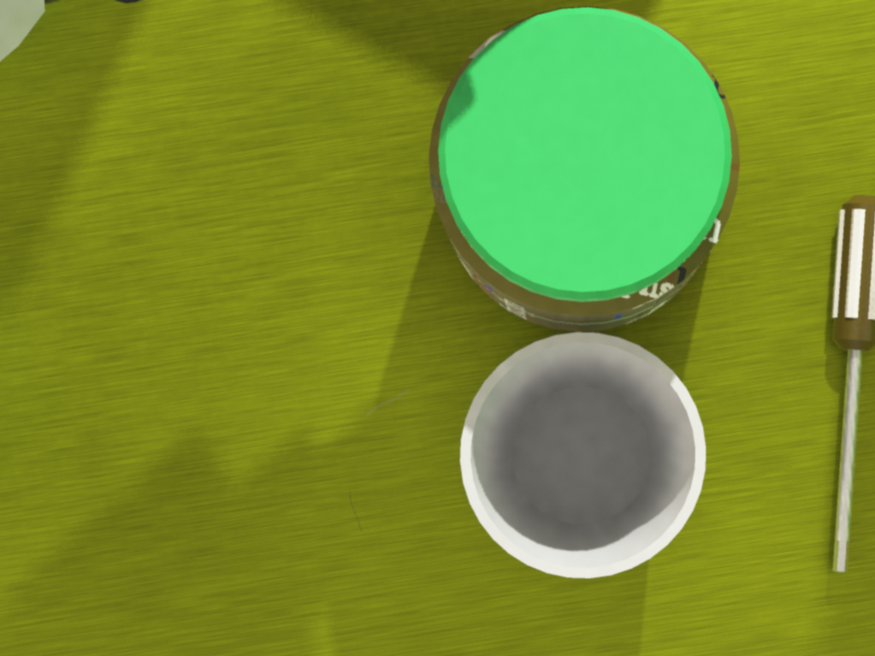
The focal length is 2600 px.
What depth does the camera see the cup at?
838 mm
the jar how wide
88 mm
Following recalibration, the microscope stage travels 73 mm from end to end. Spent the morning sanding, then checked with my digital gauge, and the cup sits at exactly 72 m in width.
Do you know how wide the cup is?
Roughly 72 mm. The 72 m figure must have the wrong number or unit.
